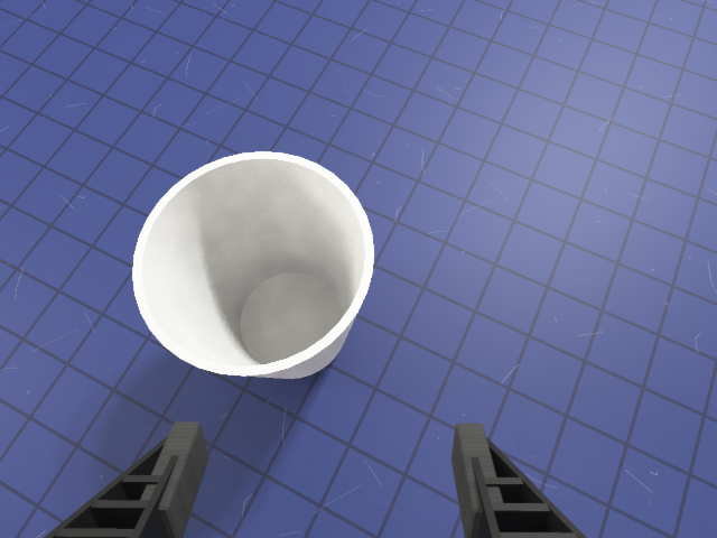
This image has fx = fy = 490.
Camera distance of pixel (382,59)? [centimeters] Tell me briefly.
The distance from the camera to pixel (382,59) is 31.4 cm.

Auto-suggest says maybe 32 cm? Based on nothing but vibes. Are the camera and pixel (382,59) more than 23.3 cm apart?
yep

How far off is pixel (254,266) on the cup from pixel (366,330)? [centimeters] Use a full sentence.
A string stretched from pixel (254,266) on the cup to pixel (366,330) would measure 6.5 cm.

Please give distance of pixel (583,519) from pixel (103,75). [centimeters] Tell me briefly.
Straight-line distance, pixel (583,519) to pixel (103,75): 36.5 cm.

